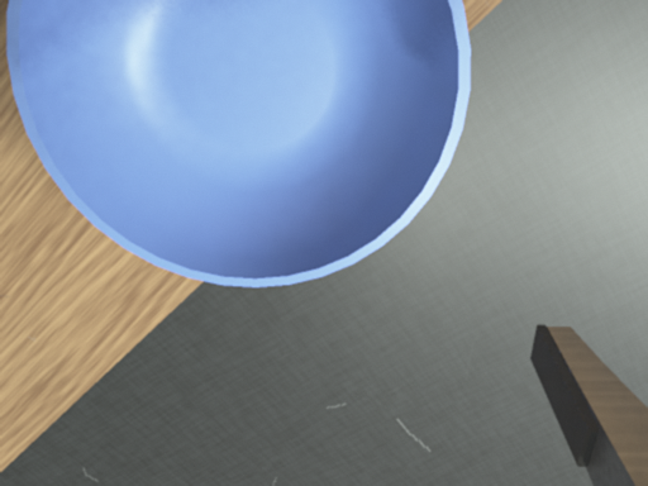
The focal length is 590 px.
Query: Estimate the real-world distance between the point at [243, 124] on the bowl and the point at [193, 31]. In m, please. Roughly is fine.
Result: 0.03
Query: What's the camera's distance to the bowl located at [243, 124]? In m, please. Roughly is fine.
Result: 0.19
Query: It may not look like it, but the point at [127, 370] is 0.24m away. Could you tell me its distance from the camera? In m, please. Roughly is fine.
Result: 0.24
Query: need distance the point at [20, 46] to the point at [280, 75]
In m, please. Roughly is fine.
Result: 0.07
